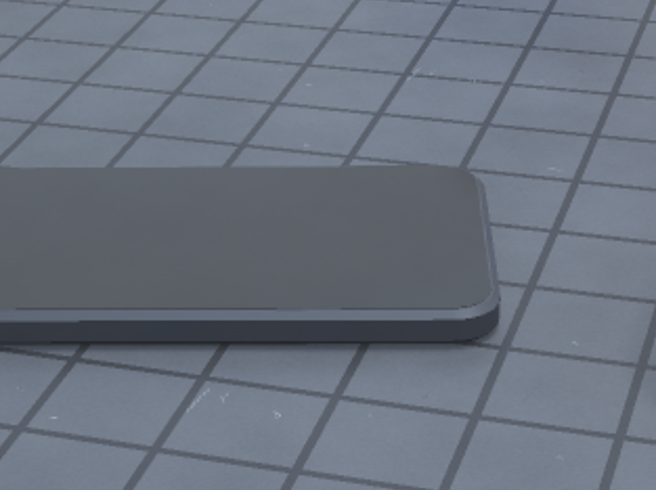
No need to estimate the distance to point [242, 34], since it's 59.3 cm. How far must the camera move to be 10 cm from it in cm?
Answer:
49.3 cm
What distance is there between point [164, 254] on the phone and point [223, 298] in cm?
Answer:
2.5 cm
